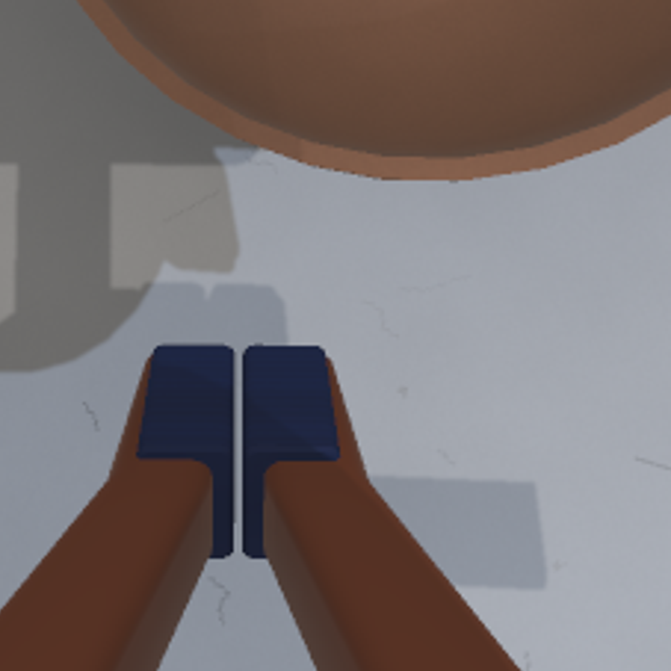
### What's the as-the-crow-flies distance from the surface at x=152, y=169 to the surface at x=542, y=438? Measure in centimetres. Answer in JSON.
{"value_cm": 7.5}

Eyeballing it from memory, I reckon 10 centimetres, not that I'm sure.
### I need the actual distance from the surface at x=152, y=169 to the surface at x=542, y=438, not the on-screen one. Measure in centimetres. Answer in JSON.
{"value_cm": 7.5}

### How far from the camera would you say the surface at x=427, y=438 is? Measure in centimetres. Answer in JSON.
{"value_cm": 14.8}

